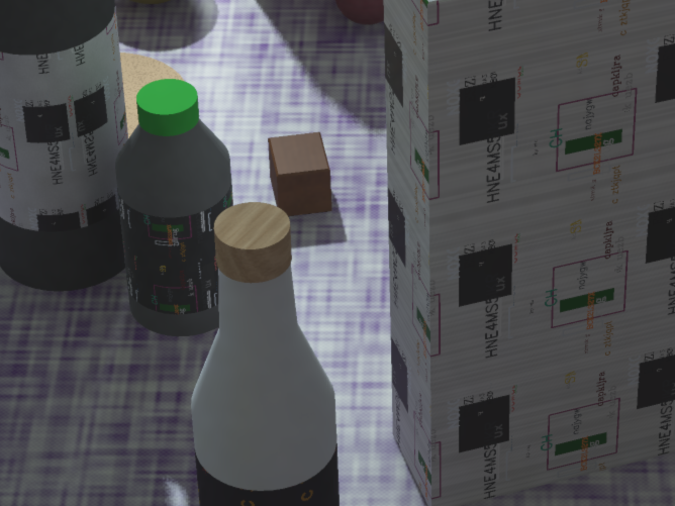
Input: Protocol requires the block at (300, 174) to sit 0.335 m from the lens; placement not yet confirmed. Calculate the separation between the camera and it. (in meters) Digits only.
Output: 1.364
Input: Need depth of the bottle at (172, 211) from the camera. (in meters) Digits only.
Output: 1.256
